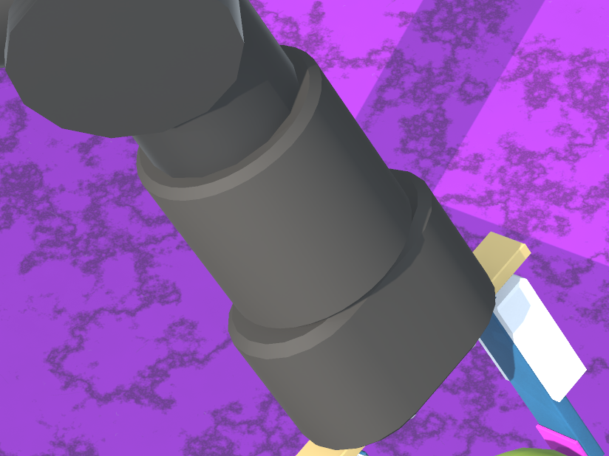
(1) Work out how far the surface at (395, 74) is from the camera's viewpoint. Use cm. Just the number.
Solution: 257.8
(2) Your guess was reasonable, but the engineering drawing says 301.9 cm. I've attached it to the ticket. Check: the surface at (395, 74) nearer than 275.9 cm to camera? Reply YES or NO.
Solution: NO
